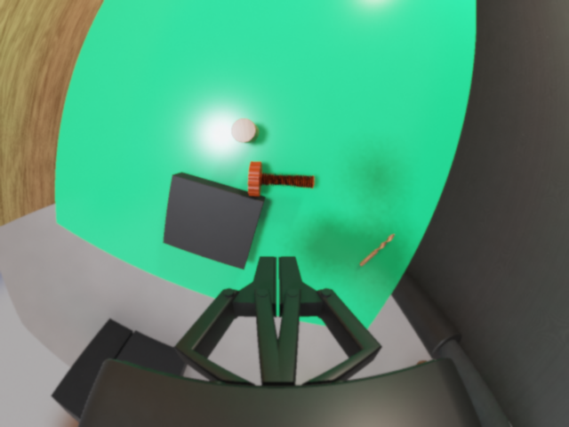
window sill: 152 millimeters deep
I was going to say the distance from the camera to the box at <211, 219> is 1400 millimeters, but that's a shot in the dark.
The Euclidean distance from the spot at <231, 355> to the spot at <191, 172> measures 1849 millimeters.
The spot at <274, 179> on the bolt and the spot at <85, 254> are 2001 millimeters apart.
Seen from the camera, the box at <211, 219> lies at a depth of 245 millimeters.
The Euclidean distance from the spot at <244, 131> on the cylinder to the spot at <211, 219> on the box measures 105 millimeters.
